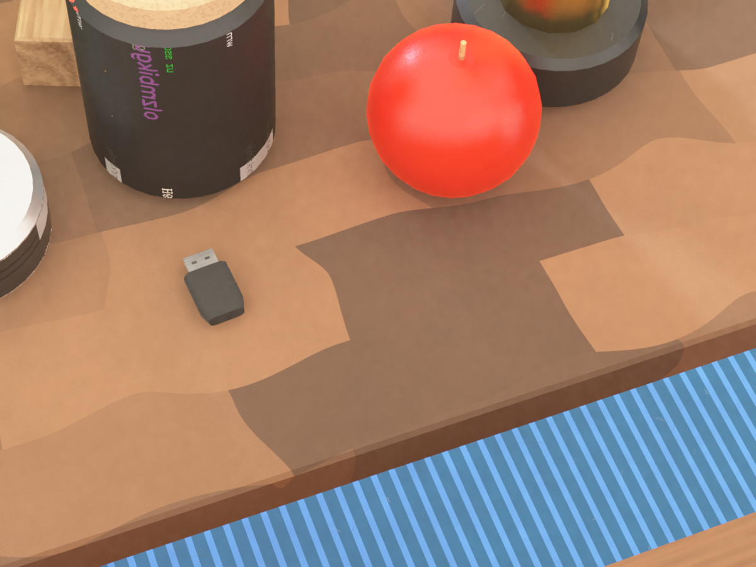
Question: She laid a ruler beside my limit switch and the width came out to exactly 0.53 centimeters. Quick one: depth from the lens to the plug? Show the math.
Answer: True size ≈ 2.1 cm
Edges: (191, 296), (233, 276)
Apparent size = √((233 - 191)² + (296 - 276)²) = 47 px
Focal length ≈ 1550 px
Distance from the camera = focal length · true size / apparent size = 1550 · 2.1 / 47 = 69.3 cm
